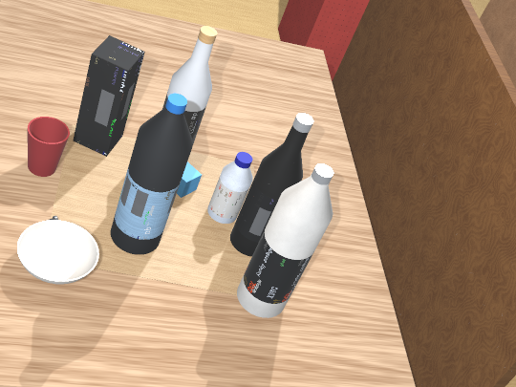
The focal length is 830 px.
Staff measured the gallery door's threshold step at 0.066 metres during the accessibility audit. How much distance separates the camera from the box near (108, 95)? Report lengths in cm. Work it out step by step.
Physical size ≈ 21.8 cm
Edges: (92, 149), (121, 41)
Size in pixels = √((121 - 92)² + (149 - 41)²) = 112 px
Distance = focal length × physical size / size in pixels = 830 × 21.8 / 112 = 161.6 cm
